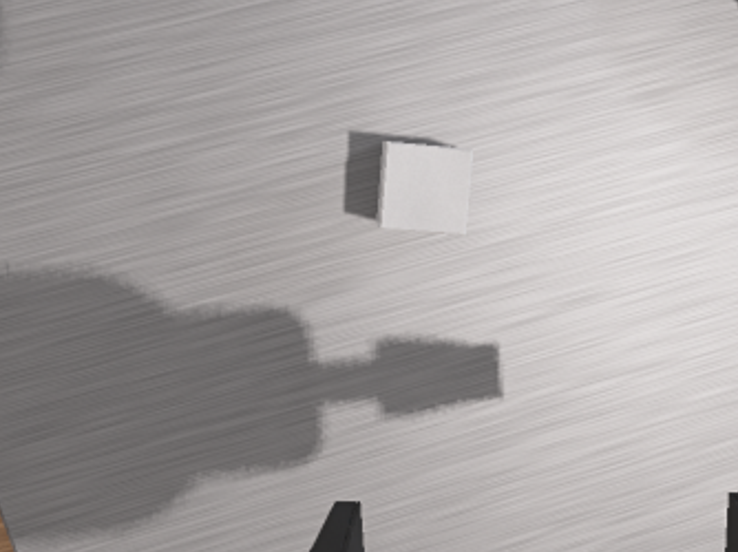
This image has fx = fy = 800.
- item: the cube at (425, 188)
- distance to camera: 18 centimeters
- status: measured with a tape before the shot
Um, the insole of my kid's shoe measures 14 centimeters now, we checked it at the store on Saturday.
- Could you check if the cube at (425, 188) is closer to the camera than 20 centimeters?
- Yes
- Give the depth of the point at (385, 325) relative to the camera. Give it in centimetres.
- About 21 centimeters
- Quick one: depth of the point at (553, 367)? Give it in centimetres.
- About 21 centimeters
